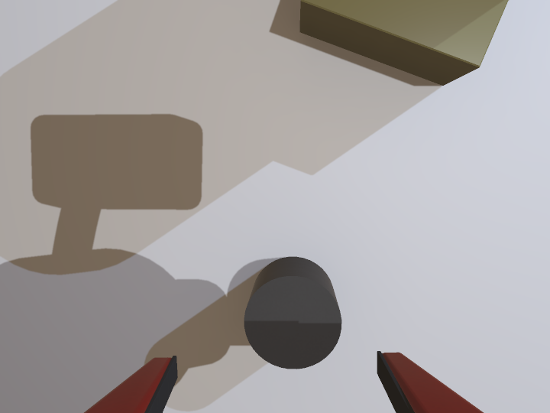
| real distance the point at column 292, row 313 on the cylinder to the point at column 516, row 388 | 4.4in |
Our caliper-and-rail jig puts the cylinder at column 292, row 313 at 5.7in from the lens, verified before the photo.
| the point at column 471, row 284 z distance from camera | 6.6in |
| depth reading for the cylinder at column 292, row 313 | 5.7in |
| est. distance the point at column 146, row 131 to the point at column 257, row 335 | 3.9in |
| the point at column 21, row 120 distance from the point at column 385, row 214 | 6.6in |
